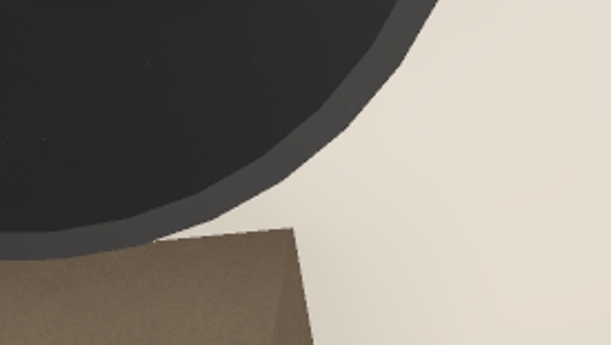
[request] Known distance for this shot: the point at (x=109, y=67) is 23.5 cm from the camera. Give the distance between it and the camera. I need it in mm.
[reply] 235
